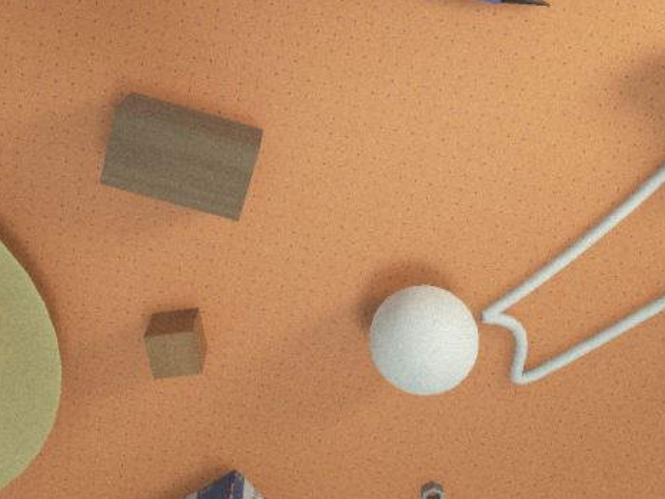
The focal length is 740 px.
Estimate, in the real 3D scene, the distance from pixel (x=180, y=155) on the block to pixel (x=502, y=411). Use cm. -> ~24.6 centimetres
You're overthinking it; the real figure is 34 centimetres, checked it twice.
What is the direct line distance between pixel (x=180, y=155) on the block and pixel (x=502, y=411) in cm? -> 34 centimetres
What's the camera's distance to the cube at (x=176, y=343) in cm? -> ~53.7 centimetres
